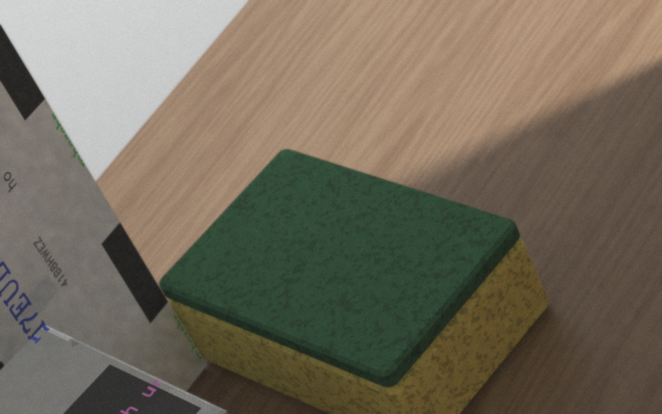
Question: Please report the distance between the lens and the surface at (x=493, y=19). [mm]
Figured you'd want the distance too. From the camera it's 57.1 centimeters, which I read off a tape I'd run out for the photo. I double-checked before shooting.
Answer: 571 mm

